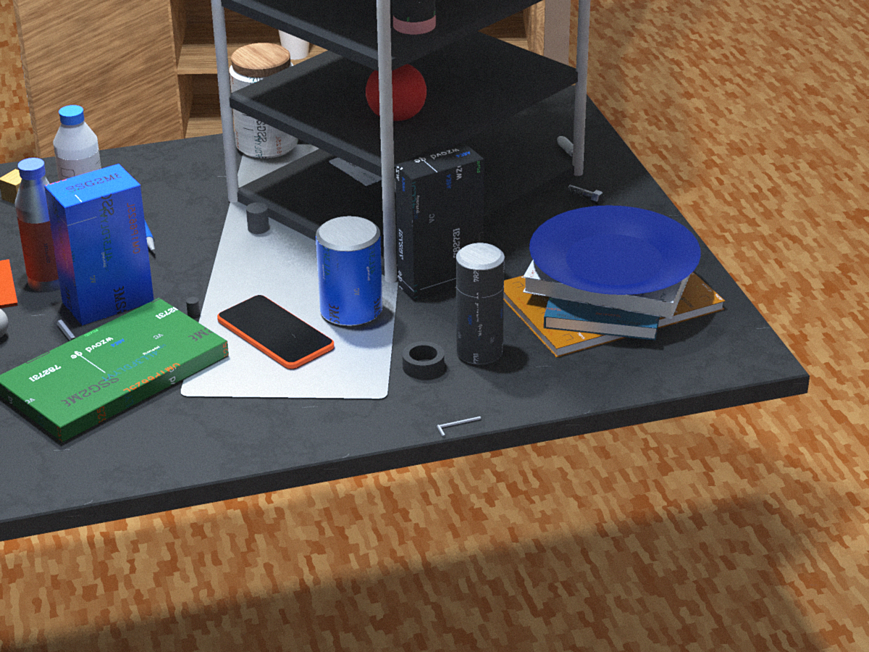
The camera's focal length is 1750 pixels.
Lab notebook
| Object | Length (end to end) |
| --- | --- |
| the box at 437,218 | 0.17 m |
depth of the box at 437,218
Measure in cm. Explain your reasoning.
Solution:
Physical size = 17.0 cm (given)
Opposite edges: (439, 152), (442, 292)
Size in the image = sqrt((442 - 439)^2 + (292 - 152)^2) = 140 px
Depth = focal length * physical size / size in the image = 1750 * 17.0 / 140 = 212.5 cm
